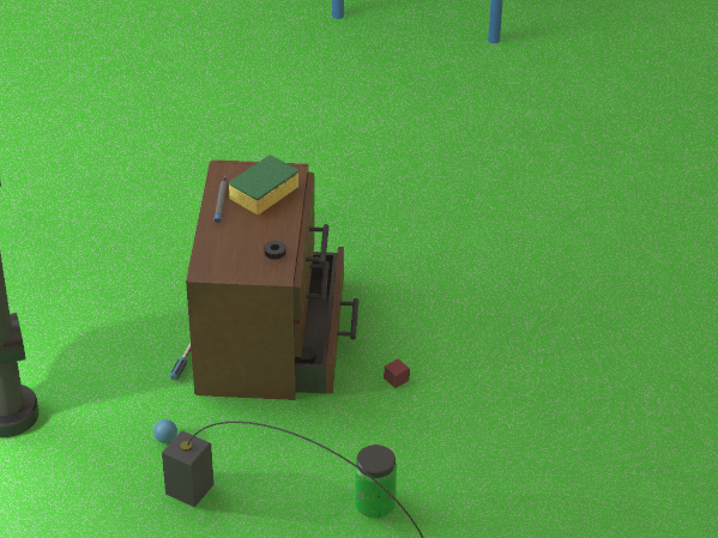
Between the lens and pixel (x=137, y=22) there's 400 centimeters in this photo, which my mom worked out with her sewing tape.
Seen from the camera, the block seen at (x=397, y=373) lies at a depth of 309 centimeters.
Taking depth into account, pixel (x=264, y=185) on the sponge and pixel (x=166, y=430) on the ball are 47 centimeters apart.
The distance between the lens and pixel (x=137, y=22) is 400 centimeters.
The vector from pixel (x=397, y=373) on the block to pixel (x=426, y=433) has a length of 13 centimeters.
